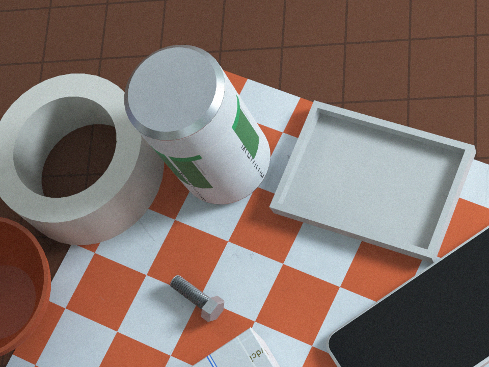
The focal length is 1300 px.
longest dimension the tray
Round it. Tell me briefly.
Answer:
12 cm end to end.
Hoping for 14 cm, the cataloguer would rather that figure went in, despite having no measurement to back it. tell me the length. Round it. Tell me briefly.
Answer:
It measures roughly 12 cm.
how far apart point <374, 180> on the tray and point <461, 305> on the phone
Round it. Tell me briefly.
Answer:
Somewhere around 11 cm.
